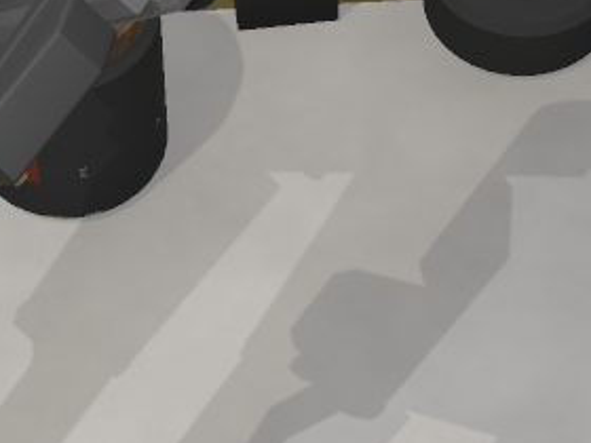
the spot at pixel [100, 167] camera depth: 4.1 ft
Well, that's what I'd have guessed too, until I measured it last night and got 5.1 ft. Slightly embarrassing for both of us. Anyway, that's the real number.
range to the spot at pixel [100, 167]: 5.1 ft
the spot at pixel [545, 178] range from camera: 5.3 ft
